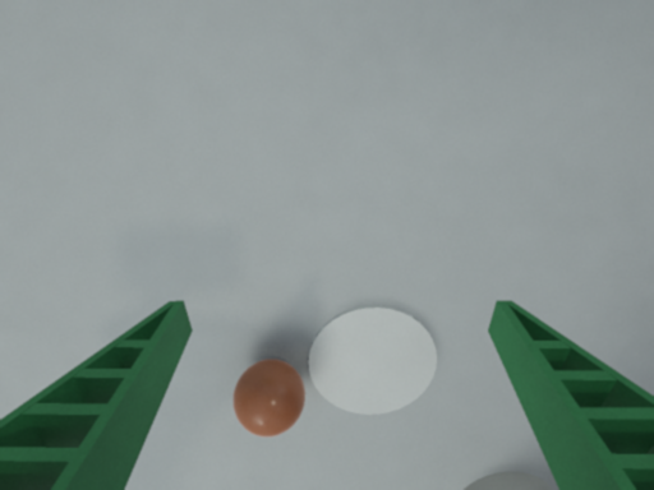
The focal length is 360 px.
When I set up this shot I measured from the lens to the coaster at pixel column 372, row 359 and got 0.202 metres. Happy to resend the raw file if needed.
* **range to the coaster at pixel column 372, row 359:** 0.202 metres
